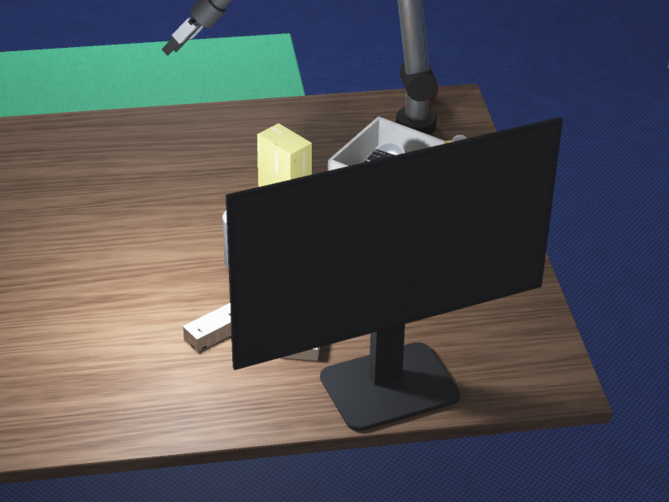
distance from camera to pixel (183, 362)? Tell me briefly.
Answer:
Maybe 278 centimetres.
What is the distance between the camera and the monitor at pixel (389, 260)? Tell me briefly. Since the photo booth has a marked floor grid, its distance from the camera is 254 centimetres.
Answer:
Based on your figure, 254 centimetres.
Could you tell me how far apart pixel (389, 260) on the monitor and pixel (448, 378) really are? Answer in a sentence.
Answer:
It comes to 32 centimetres.
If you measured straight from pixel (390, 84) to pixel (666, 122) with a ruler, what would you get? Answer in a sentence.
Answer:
It comes to 92 centimetres.
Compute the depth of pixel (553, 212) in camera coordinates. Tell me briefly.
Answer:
449 centimetres from the camera.
